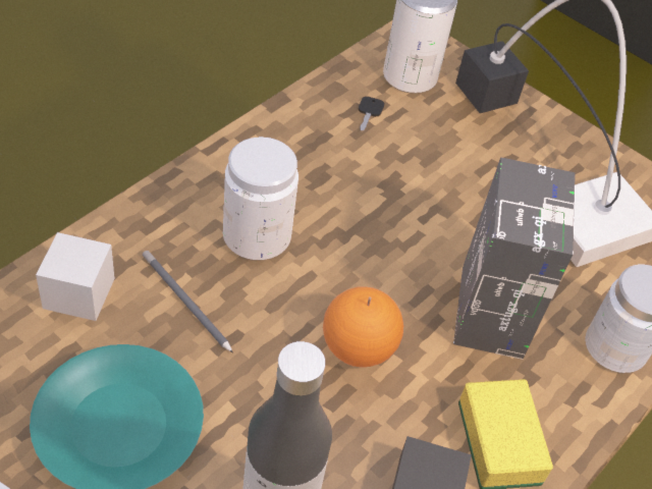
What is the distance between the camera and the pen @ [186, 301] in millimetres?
916
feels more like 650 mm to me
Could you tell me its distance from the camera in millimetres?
916
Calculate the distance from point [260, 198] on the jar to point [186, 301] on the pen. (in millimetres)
121
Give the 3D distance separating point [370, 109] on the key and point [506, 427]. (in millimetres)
435
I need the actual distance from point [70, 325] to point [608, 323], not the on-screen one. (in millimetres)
492
